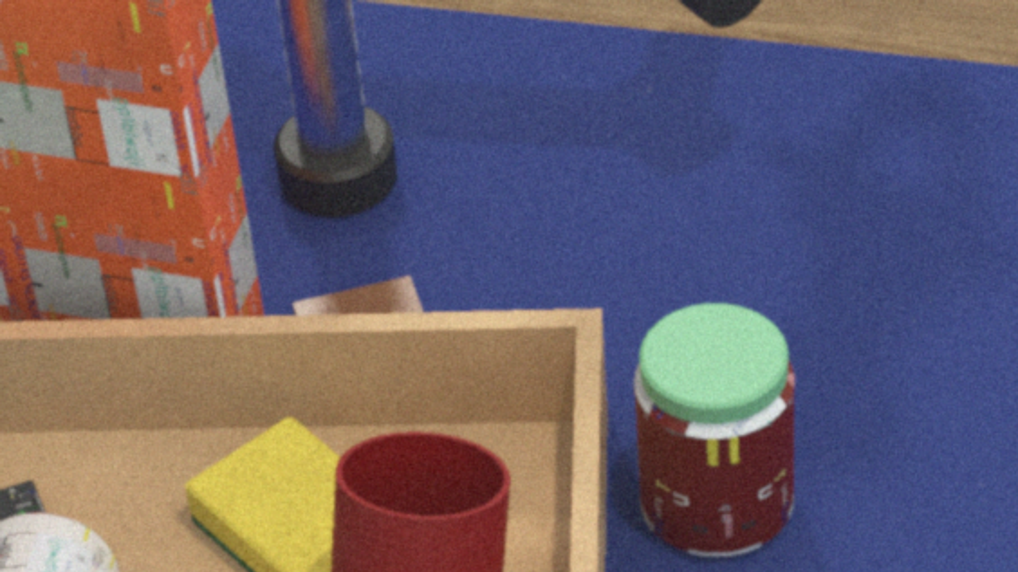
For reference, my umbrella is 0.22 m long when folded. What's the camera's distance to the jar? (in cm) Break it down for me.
Actual size ≈ 13.1 cm
Edge pixels: (713, 304), (713, 554)
Size in pixels = 554 − 304 = 250 px
Focal length ≈ 3150 px
Depth = focal length × actual size ÷ size in pixels = 3150 × 13.1 ÷ 250 = 165.1 cm
